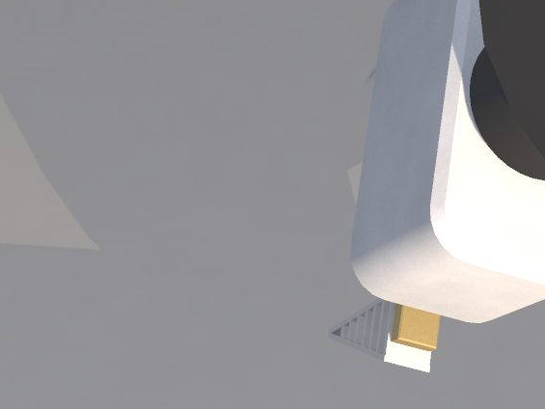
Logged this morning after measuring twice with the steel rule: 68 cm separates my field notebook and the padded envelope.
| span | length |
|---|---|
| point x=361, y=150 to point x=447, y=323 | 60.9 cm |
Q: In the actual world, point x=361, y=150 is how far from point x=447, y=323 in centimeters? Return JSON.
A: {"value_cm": 60.9}
